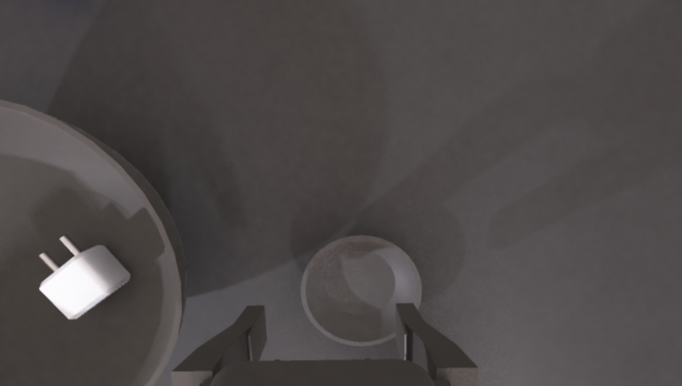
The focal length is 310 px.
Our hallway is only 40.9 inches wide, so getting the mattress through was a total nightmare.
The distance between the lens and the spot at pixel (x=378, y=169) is 7.6 inches.
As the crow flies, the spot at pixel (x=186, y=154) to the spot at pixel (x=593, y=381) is 12.6 inches.
